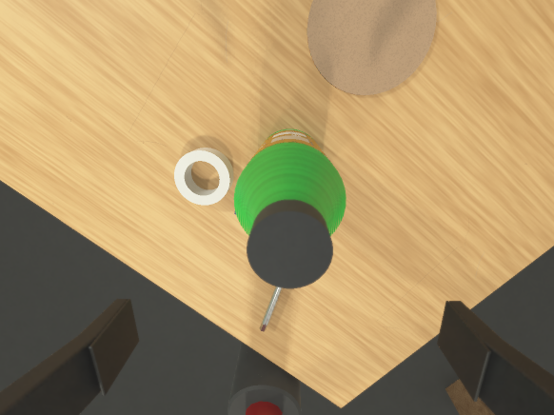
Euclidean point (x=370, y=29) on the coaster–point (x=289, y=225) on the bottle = 208 millimeters
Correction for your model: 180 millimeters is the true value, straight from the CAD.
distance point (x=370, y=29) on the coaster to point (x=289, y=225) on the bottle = 180 millimeters
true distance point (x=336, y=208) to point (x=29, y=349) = 1529 millimeters
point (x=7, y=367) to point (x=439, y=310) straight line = 1632 millimeters
